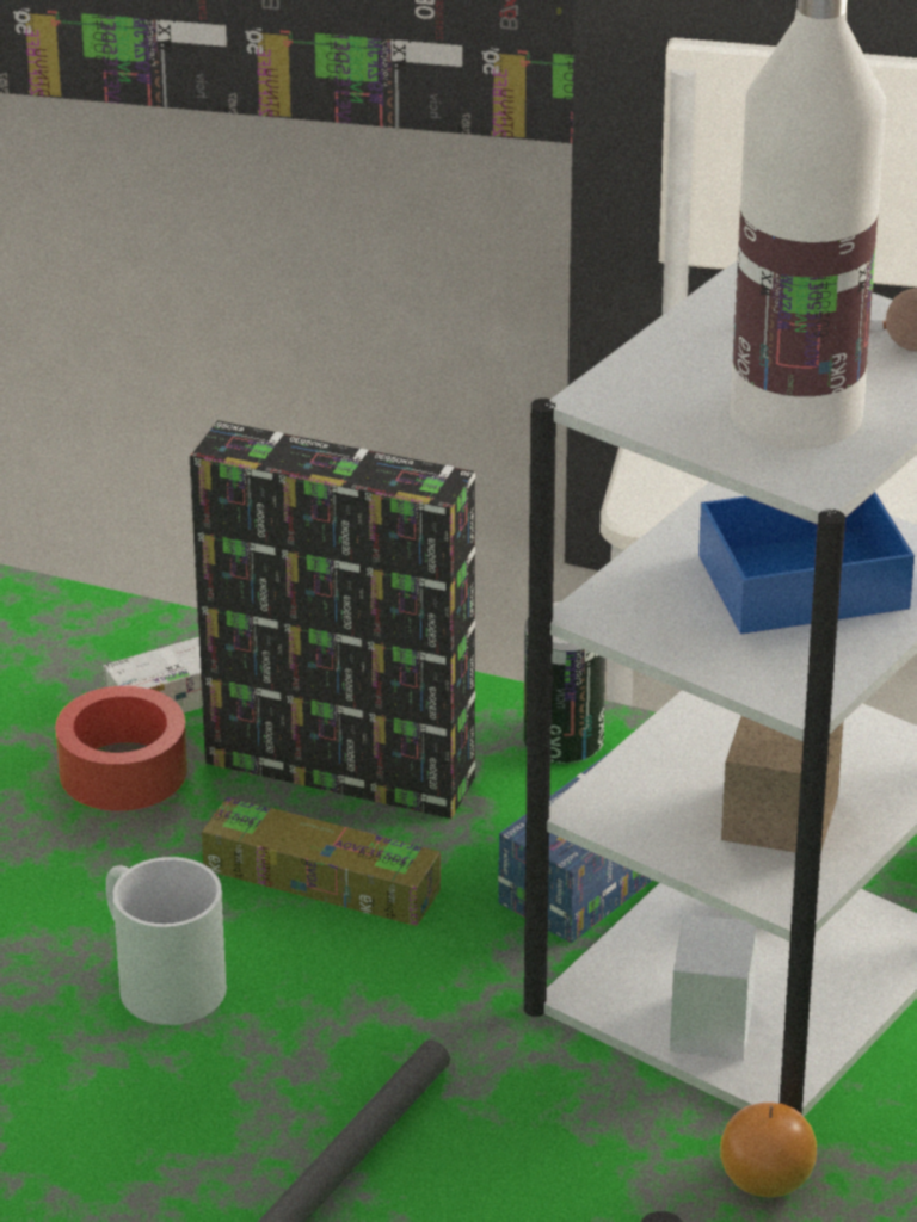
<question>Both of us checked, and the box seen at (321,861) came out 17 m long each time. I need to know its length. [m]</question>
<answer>I think there's been a mix-up: it looks like 0.19 m, not 17 m.</answer>
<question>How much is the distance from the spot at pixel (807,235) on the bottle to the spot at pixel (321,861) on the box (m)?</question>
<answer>0.75 m</answer>
